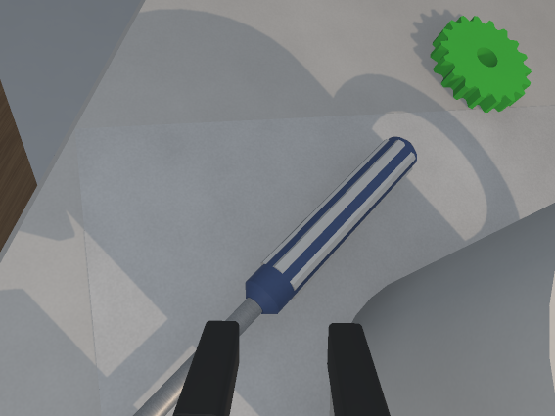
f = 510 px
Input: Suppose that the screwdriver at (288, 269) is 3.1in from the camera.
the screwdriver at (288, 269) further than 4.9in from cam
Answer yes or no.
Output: no
